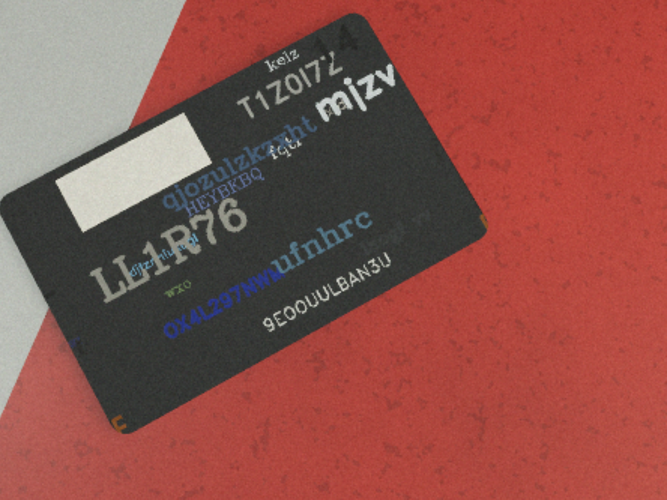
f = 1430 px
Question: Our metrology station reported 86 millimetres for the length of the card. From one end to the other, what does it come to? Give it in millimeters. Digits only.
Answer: 86

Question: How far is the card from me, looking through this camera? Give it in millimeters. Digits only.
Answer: 291

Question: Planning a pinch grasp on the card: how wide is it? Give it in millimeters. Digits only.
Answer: 54

